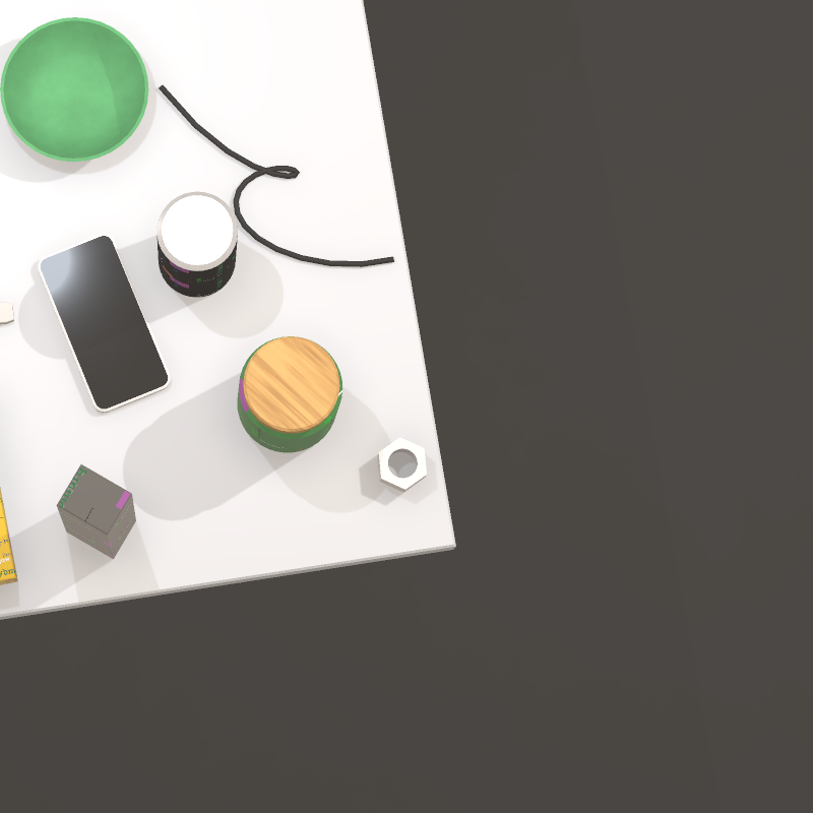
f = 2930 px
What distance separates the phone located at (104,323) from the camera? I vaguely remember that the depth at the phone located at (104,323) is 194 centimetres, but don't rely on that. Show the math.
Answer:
True span ≈ 14.4 cm
Opposite edges: (72, 245), (135, 400)
Span in the image = √((135 − 72)² + (400 − 245)²) = 167 px
Depth = focal length × true span / span in the image = 2930 × 14.4 / 167 = 252.6 cm
